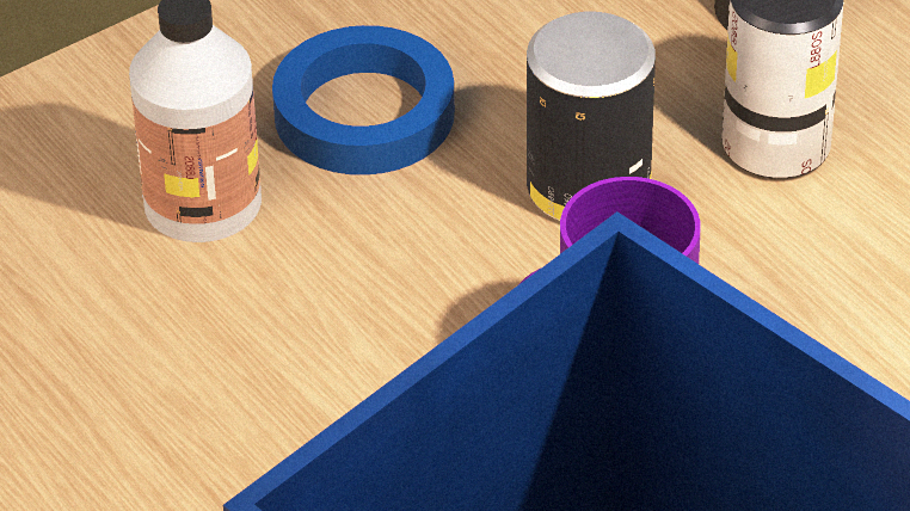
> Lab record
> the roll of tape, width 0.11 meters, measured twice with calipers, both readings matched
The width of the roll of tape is 0.11 meters.
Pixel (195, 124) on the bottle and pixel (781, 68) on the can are 0.34 meters apart.
